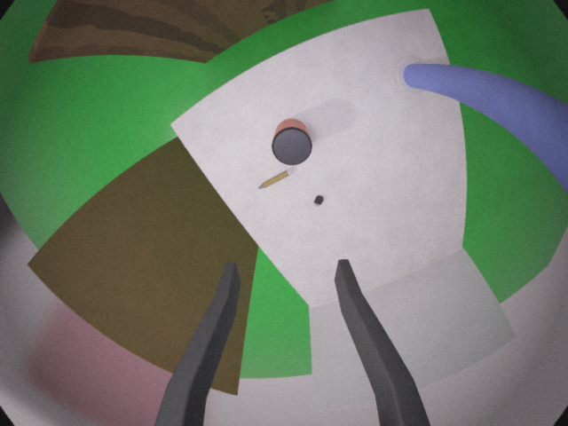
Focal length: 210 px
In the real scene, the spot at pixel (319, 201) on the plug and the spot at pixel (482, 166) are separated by 148.7 centimeters, point to point.
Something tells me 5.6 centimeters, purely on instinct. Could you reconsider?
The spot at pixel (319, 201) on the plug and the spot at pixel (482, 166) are 148.7 centimeters apart.
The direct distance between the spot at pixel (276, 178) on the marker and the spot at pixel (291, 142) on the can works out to 15.5 centimeters.
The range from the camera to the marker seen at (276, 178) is 51 centimeters.
